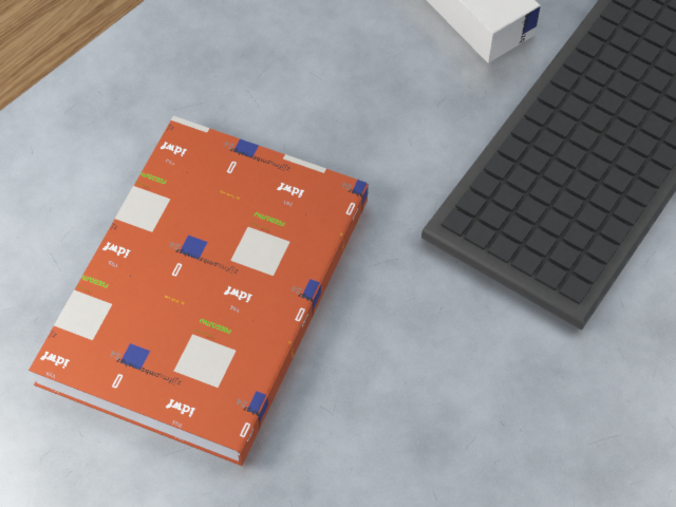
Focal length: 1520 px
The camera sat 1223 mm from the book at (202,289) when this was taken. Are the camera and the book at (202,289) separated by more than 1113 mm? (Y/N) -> Y
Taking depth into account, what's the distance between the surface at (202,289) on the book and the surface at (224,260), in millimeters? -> approximately 32 mm
